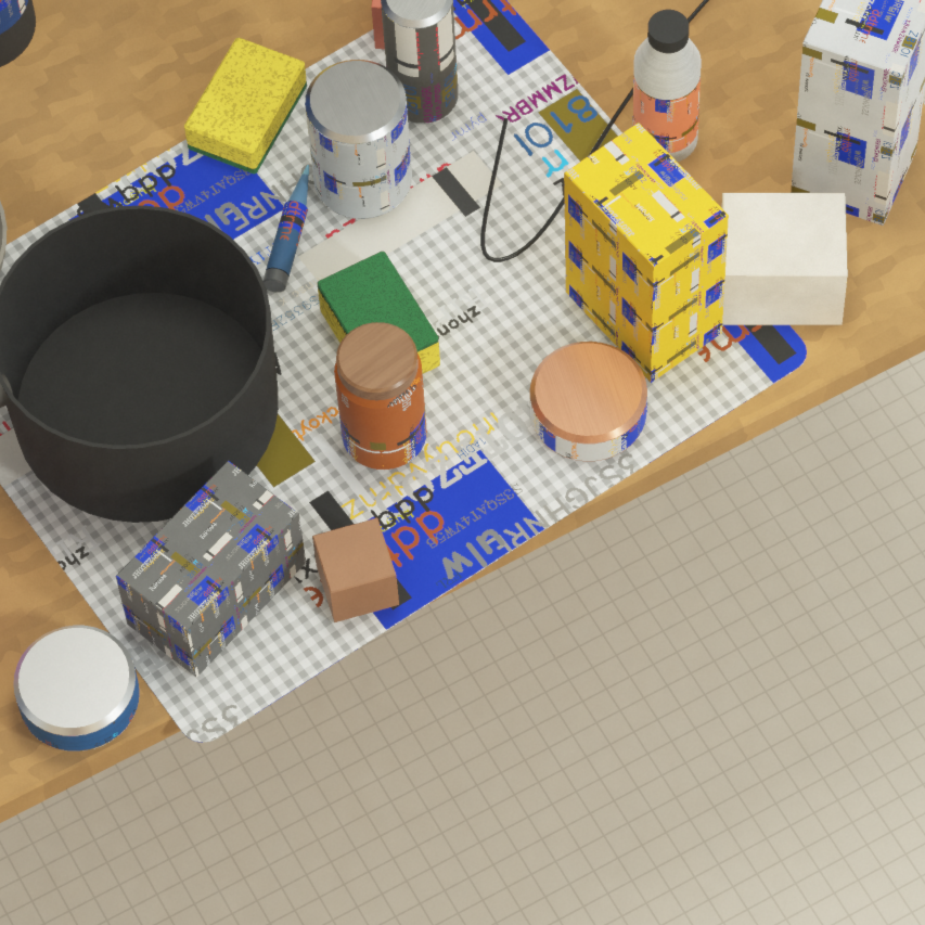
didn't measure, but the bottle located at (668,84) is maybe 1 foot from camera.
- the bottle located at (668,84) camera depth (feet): 9
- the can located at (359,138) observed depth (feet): 9
